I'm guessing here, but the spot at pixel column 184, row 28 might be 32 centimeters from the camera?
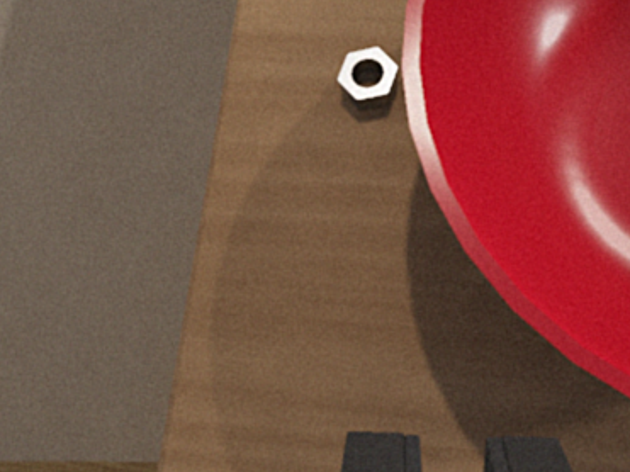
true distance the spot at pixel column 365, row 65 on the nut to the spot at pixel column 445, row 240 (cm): 5
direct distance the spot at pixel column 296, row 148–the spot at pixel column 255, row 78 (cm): 2
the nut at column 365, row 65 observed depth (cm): 18
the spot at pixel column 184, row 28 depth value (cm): 99
